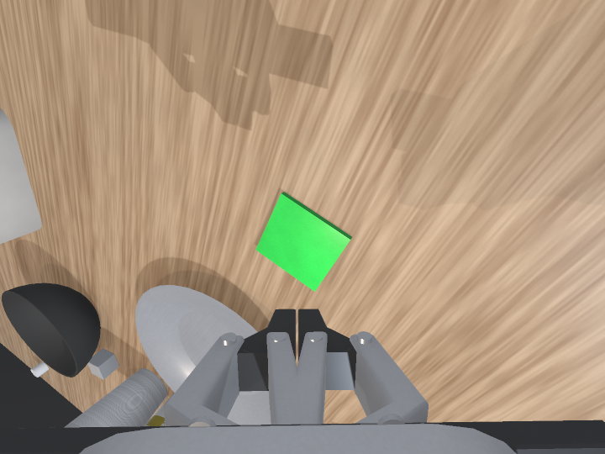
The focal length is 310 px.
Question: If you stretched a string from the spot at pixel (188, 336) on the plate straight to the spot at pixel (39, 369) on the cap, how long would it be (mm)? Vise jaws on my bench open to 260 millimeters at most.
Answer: About 526 millimeters

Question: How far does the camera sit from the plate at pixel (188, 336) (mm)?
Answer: About 342 millimeters

